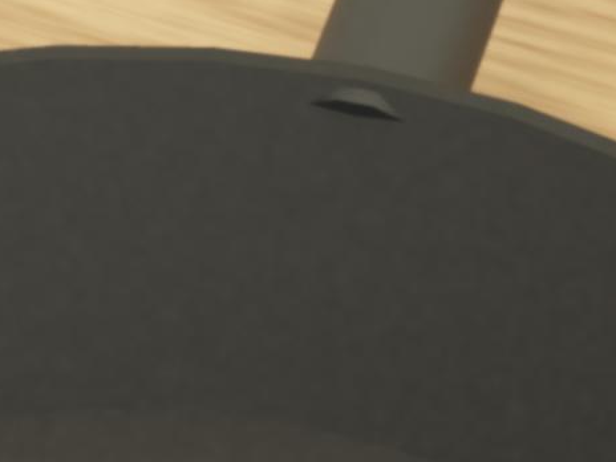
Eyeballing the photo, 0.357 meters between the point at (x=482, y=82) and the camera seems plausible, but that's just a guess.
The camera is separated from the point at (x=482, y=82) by 0.497 meters.
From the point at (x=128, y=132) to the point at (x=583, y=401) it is 0.07 meters.
